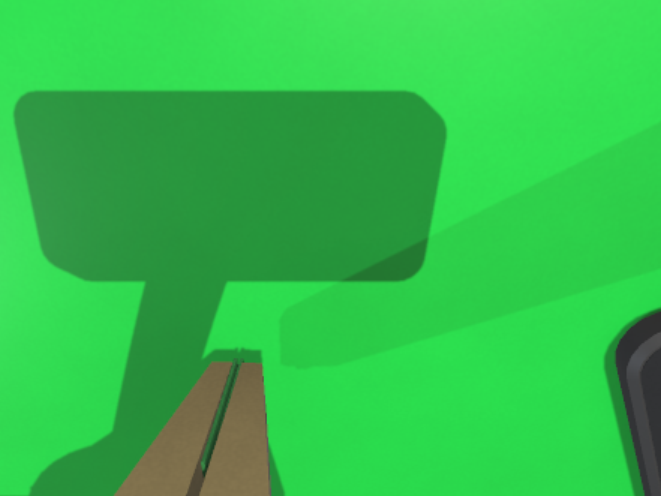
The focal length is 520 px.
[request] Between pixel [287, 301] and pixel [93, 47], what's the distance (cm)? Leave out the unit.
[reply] 5
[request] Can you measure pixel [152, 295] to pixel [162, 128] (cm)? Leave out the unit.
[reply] 3
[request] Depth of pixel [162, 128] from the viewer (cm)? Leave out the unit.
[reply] 9
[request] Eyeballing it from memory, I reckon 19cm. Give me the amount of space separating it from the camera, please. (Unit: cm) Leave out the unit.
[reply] 9
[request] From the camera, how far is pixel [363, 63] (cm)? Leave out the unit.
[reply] 8
